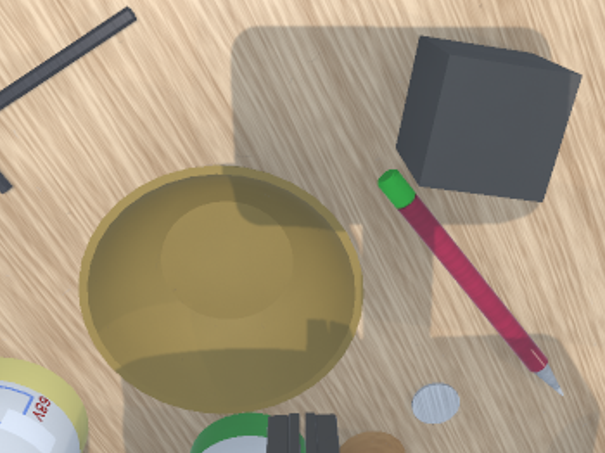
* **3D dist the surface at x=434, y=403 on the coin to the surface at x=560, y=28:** 0.16 metres
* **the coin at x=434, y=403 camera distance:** 0.3 metres
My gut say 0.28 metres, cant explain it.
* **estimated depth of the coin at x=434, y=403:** 0.3 metres
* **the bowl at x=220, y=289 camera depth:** 0.27 metres
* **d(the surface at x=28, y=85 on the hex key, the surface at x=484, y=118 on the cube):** 0.15 metres
